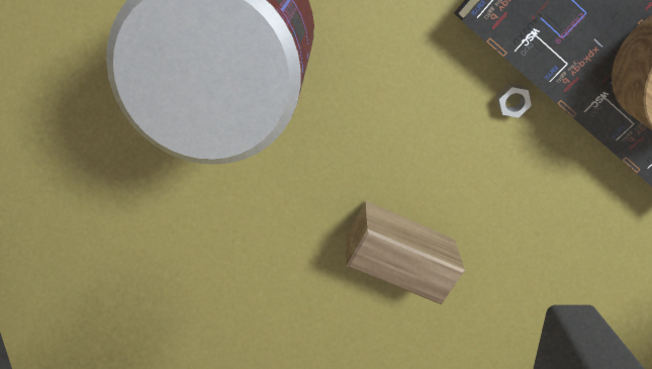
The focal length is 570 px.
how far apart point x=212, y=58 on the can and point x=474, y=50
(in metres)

0.164 metres.

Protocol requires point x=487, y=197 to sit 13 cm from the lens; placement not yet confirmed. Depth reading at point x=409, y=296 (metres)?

0.388 metres.

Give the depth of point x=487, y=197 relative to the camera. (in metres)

0.355 metres.

